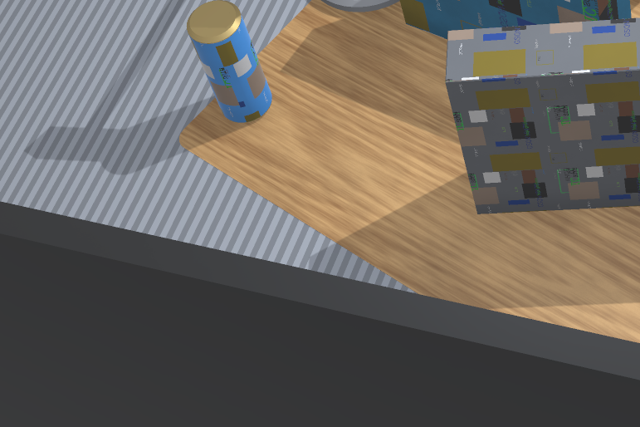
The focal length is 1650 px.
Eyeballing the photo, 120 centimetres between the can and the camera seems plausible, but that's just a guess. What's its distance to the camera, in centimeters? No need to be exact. 157 centimetres
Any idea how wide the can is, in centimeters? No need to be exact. 5 centimetres
